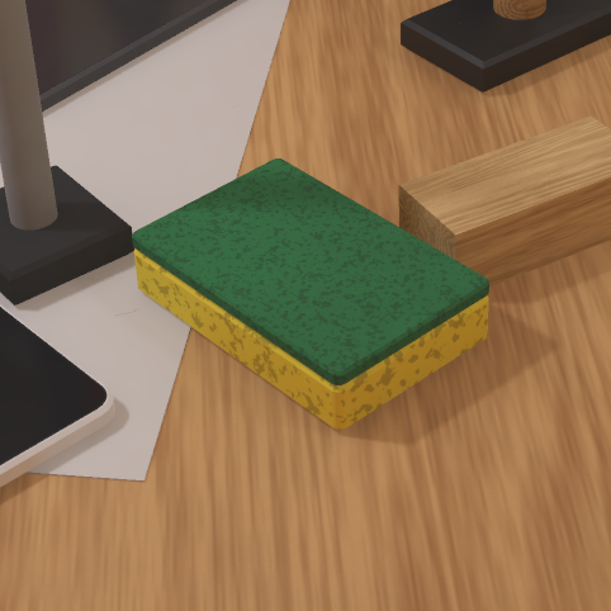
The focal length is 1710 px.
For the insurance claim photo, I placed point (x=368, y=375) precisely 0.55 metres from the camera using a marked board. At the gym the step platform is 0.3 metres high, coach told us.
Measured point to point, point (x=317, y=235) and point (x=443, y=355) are 0.06 metres apart.
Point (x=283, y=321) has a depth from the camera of 0.56 metres.
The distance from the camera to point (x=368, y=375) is 0.55 metres.
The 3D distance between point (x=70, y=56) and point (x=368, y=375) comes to 0.26 metres.
